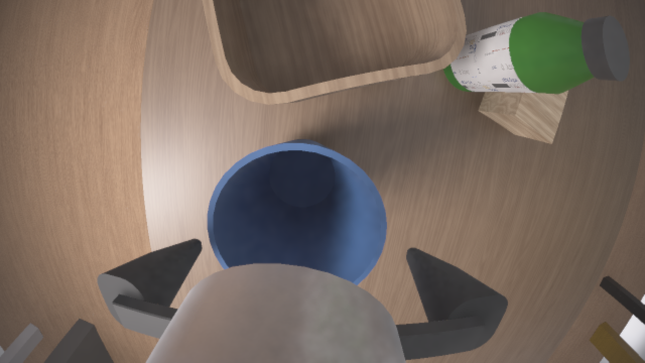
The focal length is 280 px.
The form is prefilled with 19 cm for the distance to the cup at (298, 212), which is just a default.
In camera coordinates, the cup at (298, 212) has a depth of 22 cm.
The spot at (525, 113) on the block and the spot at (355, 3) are 16 cm apart.
